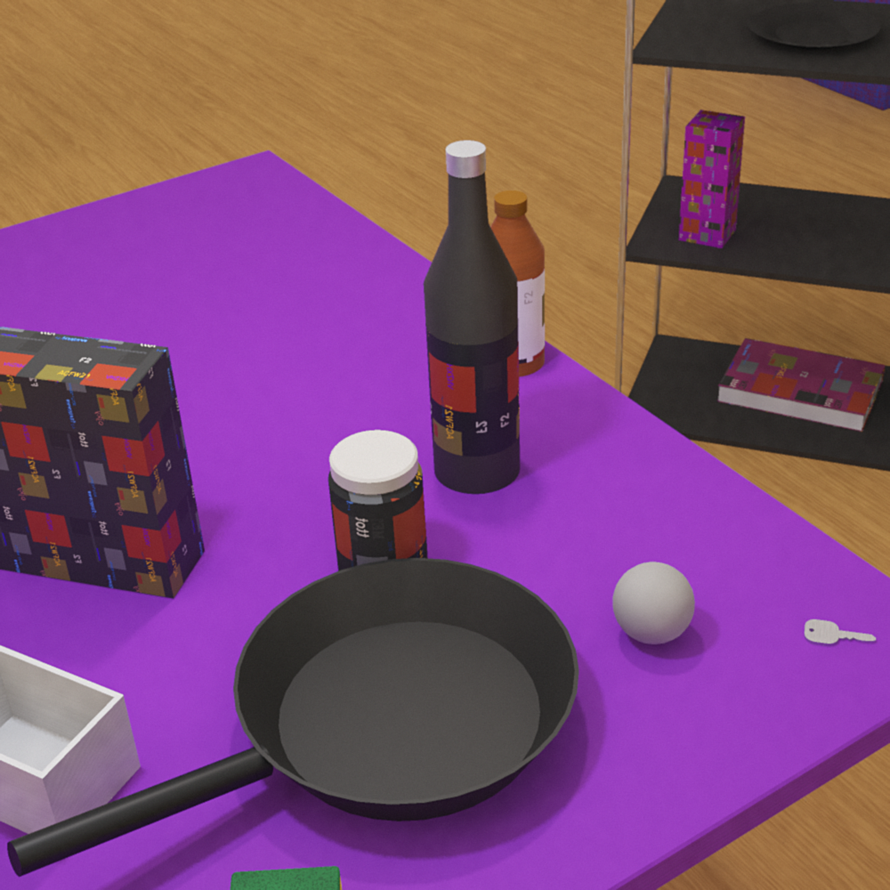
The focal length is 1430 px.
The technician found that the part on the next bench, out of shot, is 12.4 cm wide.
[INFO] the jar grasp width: 7.1 cm
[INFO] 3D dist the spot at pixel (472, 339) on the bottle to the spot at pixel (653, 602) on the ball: 25.9 cm
